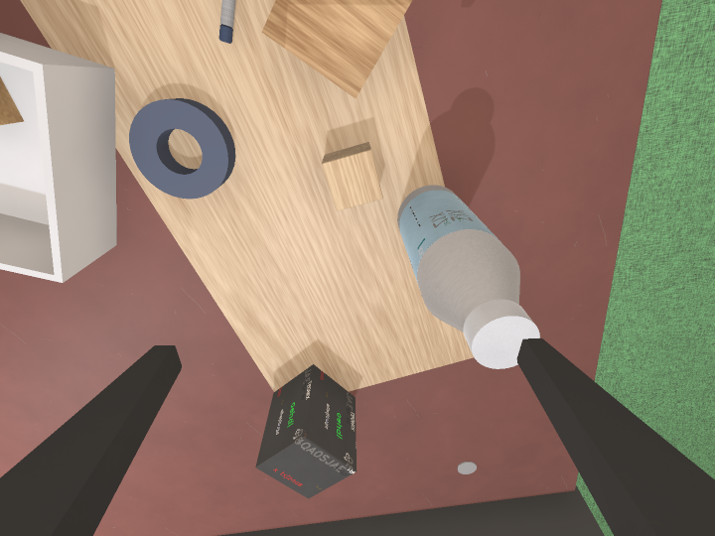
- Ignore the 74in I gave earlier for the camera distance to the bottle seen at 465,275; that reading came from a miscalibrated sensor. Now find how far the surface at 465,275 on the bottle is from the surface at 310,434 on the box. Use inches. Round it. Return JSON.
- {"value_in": 8}
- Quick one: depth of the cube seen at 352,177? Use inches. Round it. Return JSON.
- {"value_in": 10}
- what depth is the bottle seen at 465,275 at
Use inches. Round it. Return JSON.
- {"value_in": 7}
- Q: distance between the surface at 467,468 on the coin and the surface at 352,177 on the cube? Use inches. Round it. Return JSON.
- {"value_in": 16}
